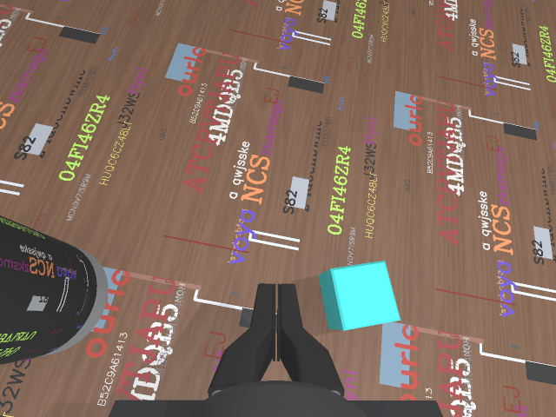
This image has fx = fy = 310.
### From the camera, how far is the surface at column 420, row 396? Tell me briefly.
Somewhere near 18.1 centimetres.

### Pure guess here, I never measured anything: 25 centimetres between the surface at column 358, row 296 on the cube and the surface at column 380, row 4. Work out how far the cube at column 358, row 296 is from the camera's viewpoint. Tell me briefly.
16.5 centimetres.

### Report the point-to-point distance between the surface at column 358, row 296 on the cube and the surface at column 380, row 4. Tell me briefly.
Around 27.1 centimetres.

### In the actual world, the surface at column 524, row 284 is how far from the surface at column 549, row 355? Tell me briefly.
About 4.4 centimetres.

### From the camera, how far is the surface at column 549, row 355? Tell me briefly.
Depth: 19.7 centimetres.

